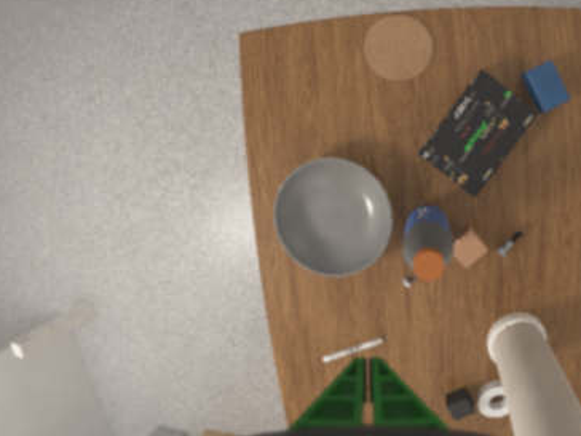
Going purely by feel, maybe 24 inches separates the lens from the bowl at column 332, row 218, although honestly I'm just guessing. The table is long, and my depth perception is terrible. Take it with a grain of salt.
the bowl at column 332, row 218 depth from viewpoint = 22.1 inches
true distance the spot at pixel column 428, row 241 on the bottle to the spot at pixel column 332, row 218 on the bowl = 7.7 inches
